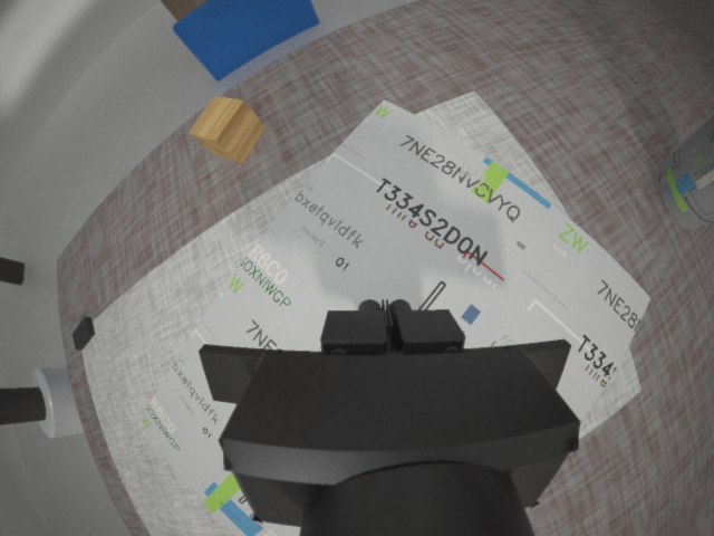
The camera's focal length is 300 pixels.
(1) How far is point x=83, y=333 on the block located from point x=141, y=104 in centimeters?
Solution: Around 196.8cm.
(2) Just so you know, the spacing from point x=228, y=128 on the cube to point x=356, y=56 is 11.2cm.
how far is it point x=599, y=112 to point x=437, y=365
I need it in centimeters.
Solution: It comes to 21.2cm.
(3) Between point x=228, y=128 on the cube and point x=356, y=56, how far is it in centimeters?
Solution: That's given as 11.2cm.
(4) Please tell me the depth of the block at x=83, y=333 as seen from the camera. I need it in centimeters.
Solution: That's 18.8cm.
